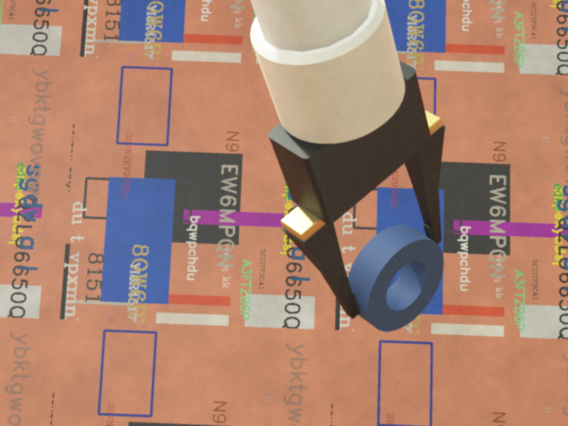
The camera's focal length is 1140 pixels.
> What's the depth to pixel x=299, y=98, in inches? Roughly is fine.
Roughly 21 inches.
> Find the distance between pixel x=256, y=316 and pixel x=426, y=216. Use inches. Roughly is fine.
roughly 35 inches
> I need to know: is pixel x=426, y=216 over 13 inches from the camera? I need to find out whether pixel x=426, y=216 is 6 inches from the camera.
yes
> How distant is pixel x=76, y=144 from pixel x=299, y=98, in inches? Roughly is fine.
Approximately 43 inches.
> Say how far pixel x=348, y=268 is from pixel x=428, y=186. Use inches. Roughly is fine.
roughly 36 inches
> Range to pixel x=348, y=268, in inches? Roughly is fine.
Pixel x=348, y=268 sits about 60 inches away.
